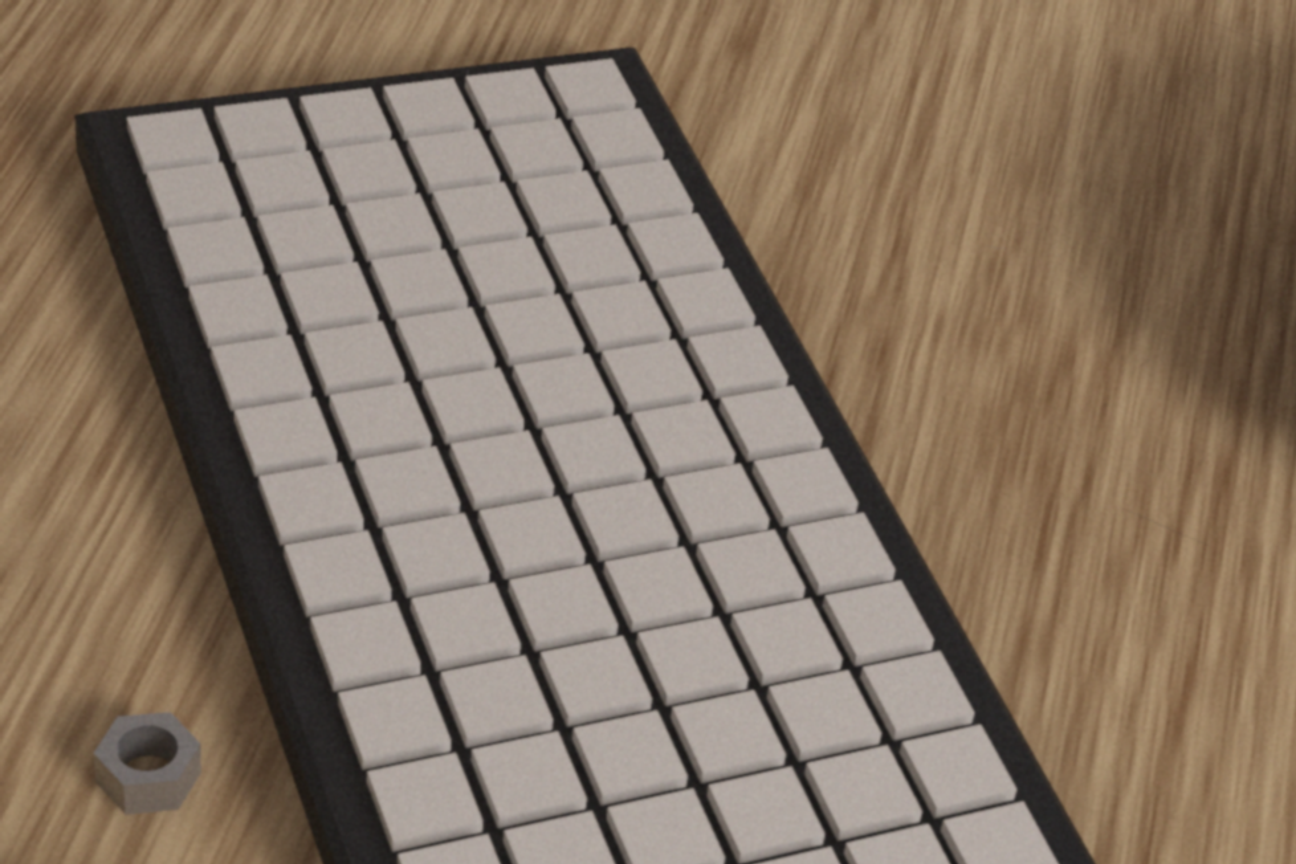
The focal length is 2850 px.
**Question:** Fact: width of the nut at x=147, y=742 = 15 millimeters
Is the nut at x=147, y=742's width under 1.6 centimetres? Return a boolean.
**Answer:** true

